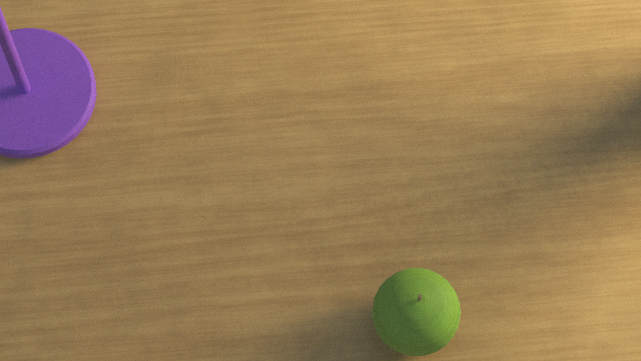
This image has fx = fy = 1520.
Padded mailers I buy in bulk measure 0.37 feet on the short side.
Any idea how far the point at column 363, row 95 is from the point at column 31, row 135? 0.9 feet
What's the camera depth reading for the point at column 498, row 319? 4 feet
